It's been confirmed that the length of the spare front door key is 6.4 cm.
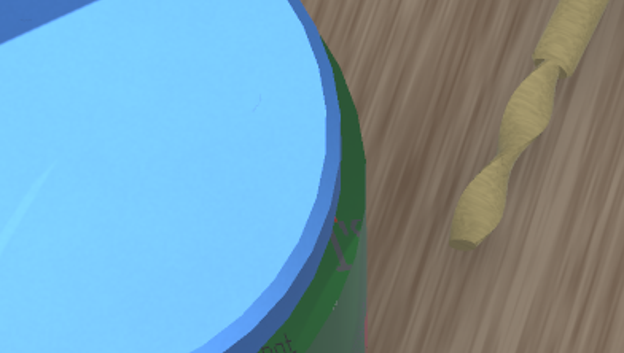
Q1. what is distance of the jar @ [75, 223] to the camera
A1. 40.1 cm

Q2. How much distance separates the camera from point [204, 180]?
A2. 40.3 cm

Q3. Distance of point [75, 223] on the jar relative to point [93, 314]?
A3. 1.4 cm

